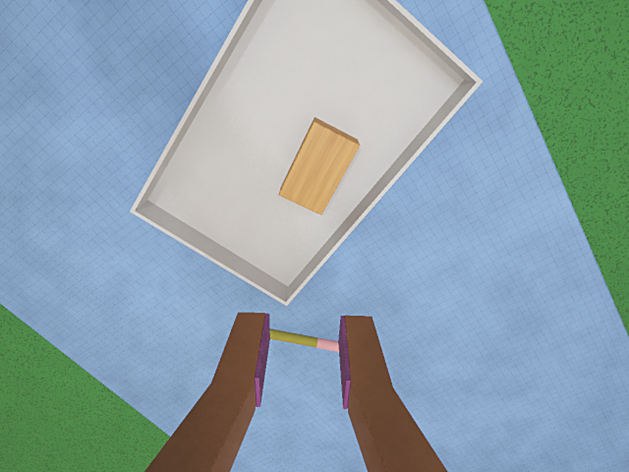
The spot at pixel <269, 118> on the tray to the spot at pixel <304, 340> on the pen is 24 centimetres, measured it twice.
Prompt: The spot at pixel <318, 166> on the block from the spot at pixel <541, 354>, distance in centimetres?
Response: 34.6 centimeters

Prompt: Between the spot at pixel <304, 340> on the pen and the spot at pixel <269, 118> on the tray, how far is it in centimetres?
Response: 24 centimeters

